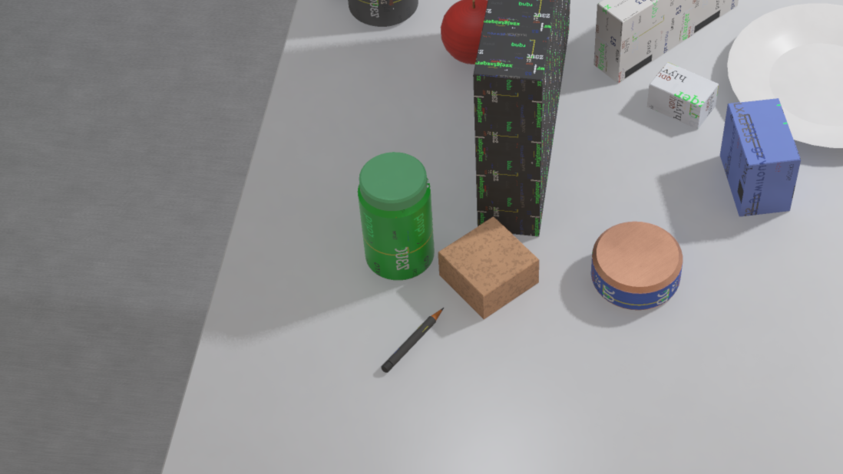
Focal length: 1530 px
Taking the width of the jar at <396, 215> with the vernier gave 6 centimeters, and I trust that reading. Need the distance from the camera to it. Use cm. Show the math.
Actual size = 6.0 cm (from the question)
Opposite edges: (361, 218), (431, 213)
Size in pixels = sqrt((431 - 361)**2 + (218 - 213)**2) = 70 px
Depth = focal length * actual size / size in pixels = 1530 * 6.0 / 70 = 131.1 cm
